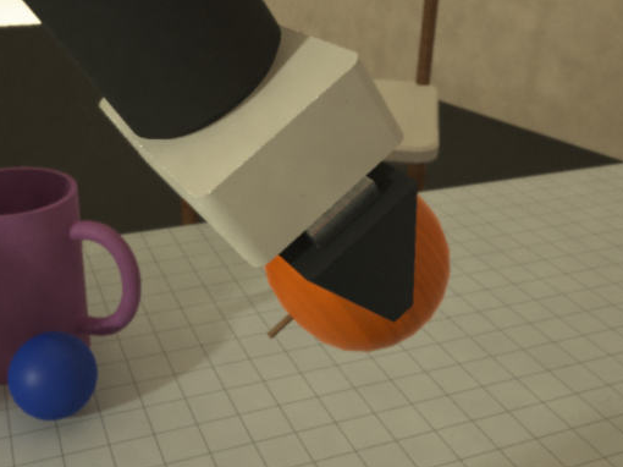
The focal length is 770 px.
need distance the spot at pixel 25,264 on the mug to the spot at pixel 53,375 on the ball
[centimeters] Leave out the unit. 5.8
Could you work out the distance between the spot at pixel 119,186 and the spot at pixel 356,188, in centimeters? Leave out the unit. 209.4
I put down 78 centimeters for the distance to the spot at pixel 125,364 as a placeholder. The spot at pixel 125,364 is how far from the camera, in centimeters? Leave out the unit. 42.1
